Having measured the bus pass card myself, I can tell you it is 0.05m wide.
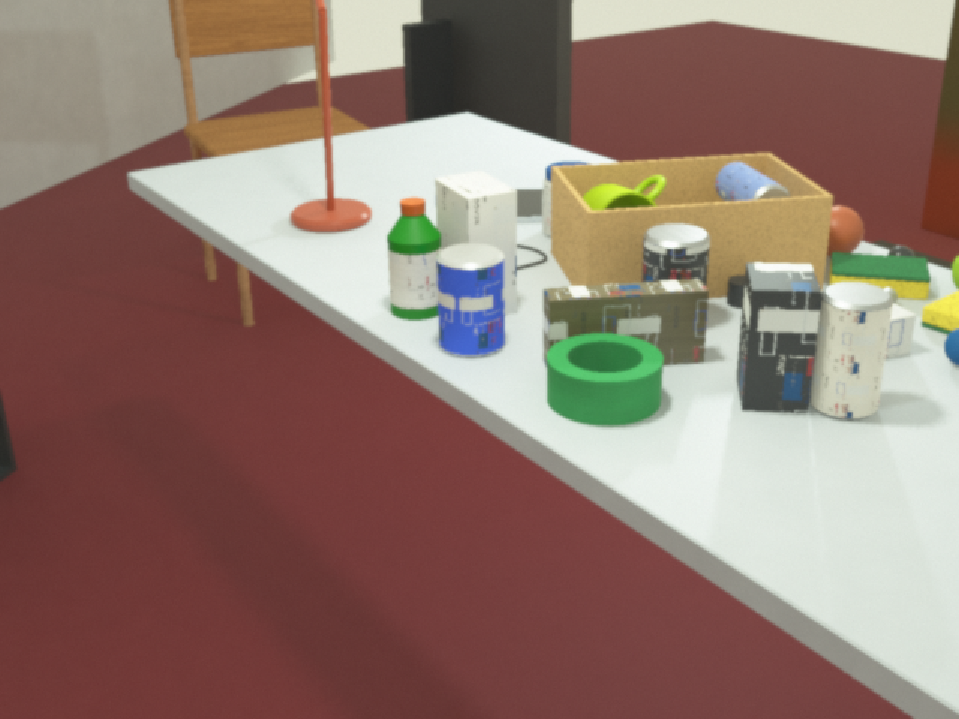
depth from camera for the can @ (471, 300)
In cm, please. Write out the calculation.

Physical span ≈ 7.1 cm
Edge pixels: (438, 300), (504, 300)
Span in the image = 504 - 438 = 66 px
Focal length ≈ 1170 px
Distance from the camera = focal length × physical span / span in the image = 1170 × 7.1 / 66 = 125.9 cm
